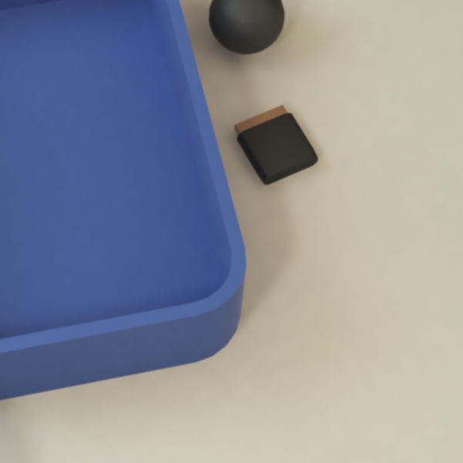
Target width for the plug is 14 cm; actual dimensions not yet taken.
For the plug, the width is 3 cm.
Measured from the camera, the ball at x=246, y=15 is 80 cm away.
